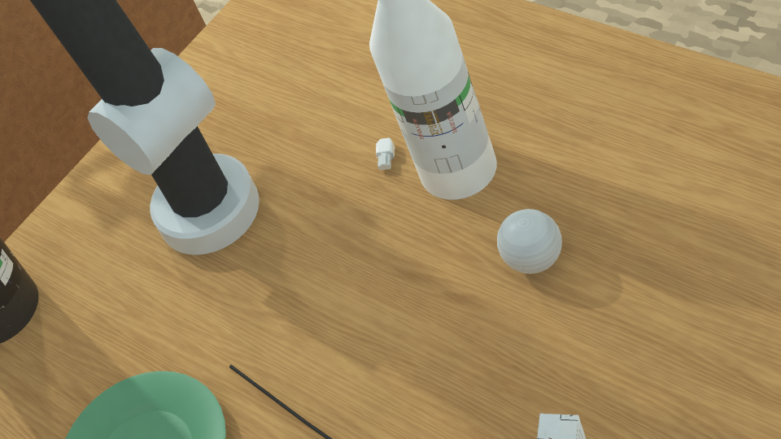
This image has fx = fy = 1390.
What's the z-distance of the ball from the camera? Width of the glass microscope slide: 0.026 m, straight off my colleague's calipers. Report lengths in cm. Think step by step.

Real size ≈ 5.5 cm
Opposite edges: (506, 218), (551, 263)
Size in pixels = √((551 - 506)² + (263 - 218)²) = 64 px
Distance = focal length · real size / size in pixels = 1390 · 5.5 / 64 = 119.5 cm
